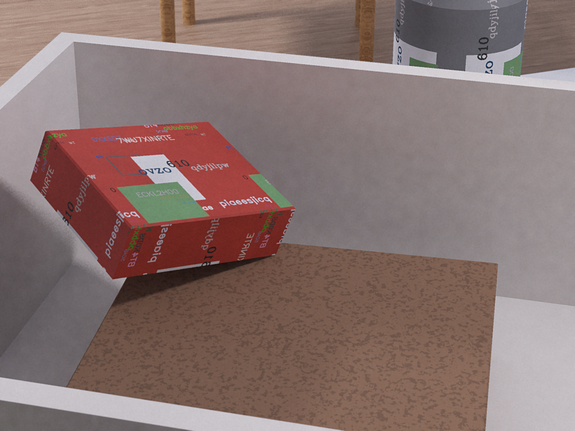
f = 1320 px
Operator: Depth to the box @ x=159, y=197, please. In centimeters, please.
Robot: 56.4 centimeters
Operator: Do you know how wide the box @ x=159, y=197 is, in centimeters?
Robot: 10.3 centimeters
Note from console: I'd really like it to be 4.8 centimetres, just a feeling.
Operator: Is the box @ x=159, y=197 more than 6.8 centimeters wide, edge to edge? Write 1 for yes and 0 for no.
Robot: 1
